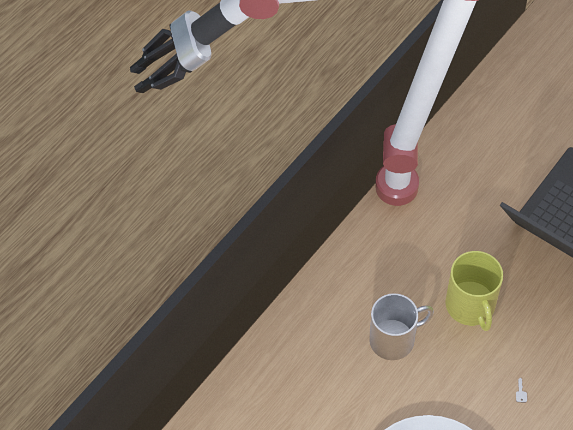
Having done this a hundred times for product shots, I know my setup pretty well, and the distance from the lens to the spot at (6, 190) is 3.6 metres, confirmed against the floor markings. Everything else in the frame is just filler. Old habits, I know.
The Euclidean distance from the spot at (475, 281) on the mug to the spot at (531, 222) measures 0.19 metres.
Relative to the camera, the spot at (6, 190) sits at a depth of 3.6 metres.
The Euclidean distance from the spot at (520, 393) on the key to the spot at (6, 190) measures 1.81 metres.
